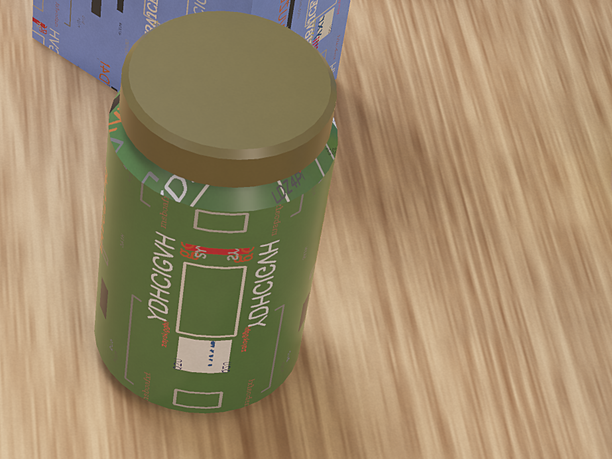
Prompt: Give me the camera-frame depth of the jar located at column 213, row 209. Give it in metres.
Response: About 0.564 m

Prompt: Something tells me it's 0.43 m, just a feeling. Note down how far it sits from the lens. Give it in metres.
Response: About 0.564 m

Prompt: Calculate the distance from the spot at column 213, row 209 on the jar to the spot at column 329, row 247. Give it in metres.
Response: About 0.135 m

